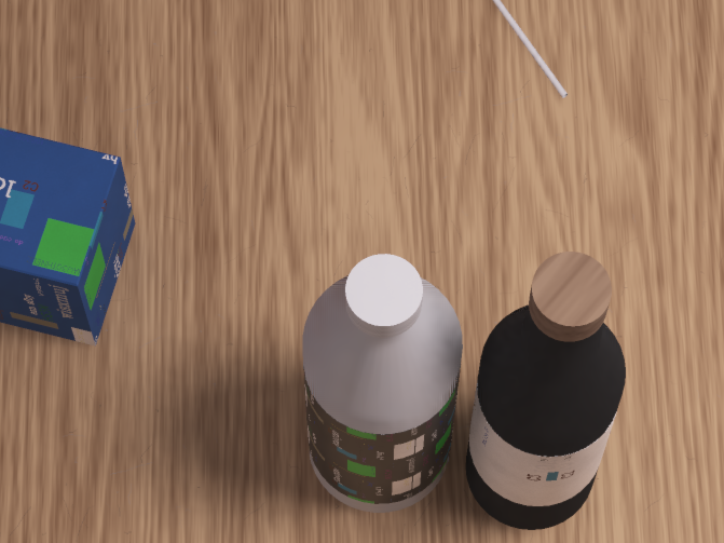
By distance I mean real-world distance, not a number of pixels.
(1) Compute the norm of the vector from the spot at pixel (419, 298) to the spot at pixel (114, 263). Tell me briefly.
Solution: Estimated: 9.6 in.
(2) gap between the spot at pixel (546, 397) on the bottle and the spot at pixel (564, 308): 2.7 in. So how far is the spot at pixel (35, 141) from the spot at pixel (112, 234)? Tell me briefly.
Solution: Straight line: 2.3 in.
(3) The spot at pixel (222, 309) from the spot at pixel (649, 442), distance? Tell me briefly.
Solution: Straight line: 8.2 in.
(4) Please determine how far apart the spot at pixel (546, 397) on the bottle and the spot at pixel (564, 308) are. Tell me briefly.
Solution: 2.7 in
